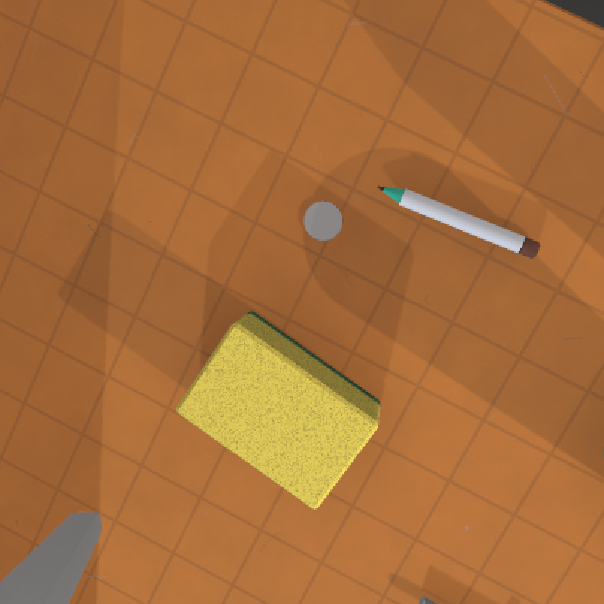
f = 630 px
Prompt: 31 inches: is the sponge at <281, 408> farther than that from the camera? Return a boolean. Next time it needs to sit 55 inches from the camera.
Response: False

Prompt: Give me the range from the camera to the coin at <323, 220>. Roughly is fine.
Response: About 14 inches.

